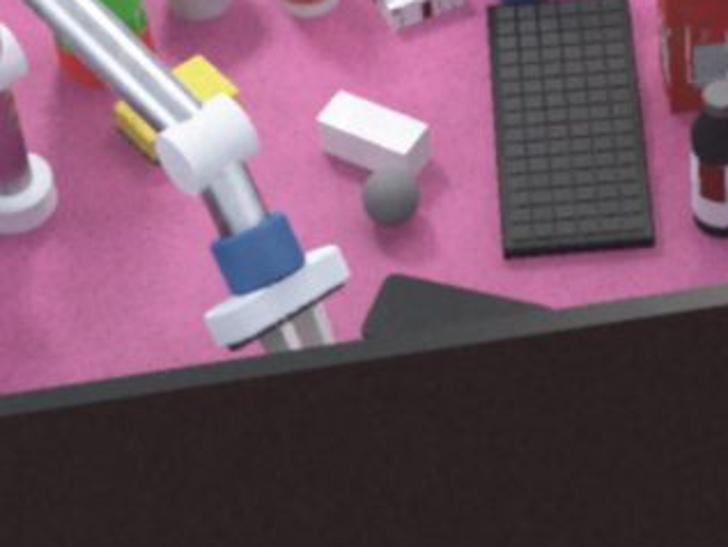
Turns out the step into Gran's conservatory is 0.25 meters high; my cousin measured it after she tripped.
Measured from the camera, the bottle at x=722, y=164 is 2.73 meters away.
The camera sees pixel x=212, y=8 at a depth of 3.03 meters.
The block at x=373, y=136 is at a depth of 2.86 meters.
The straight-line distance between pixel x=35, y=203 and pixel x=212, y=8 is 0.29 meters.
